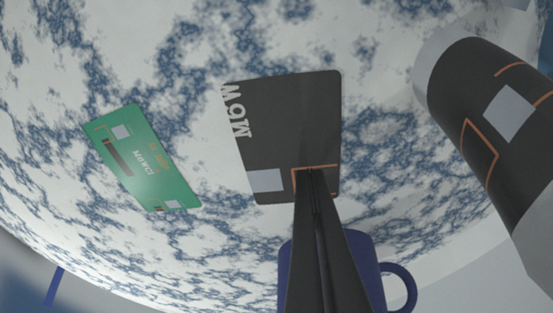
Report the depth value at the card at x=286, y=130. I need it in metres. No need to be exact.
0.12
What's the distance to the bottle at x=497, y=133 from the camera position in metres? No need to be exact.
0.05
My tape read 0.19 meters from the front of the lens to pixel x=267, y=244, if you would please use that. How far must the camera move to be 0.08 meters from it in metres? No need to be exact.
0.11
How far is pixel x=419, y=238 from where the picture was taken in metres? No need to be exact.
0.19
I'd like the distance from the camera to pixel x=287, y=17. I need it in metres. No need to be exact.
0.08
